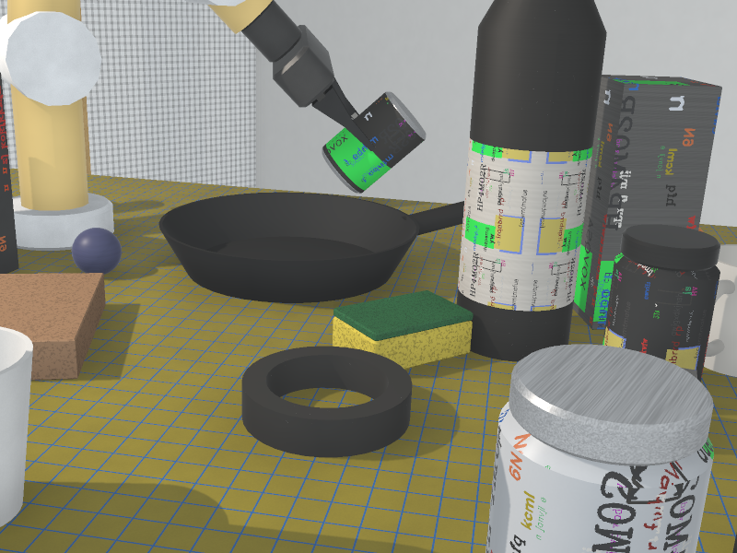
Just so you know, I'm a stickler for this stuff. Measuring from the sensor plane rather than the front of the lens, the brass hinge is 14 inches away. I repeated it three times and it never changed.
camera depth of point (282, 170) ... 177 inches.
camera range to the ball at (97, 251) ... 30 inches.
